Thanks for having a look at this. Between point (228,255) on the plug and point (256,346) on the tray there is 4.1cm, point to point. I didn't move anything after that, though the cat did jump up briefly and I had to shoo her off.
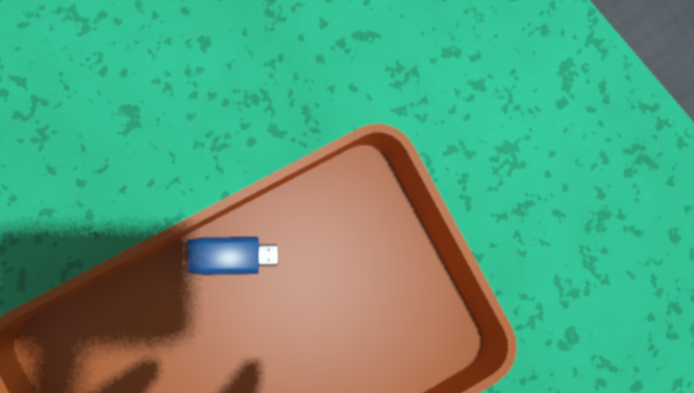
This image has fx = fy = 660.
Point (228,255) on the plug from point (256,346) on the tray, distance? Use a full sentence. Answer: From point (228,255) on the plug to point (256,346) on the tray it is 4.1cm.
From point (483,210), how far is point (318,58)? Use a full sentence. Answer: From point (483,210) to point (318,58) it is 10.2cm.
